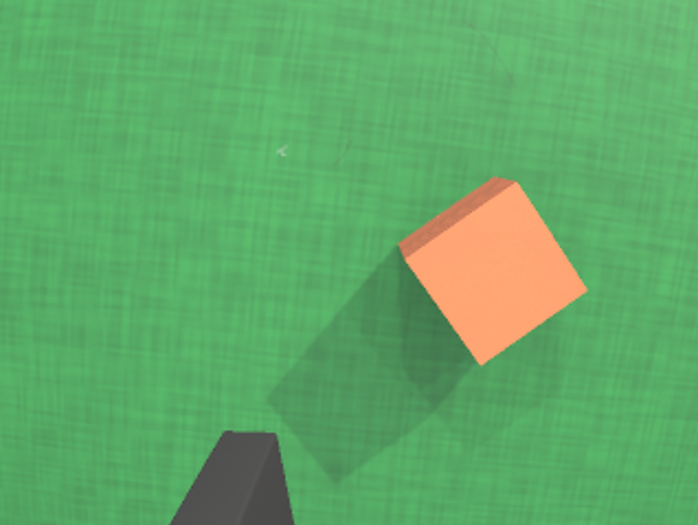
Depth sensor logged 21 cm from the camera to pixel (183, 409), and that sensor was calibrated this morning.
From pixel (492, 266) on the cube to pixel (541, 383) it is 5 cm.
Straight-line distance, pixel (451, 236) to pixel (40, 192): 10.9 cm.
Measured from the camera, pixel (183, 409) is 21 cm away.
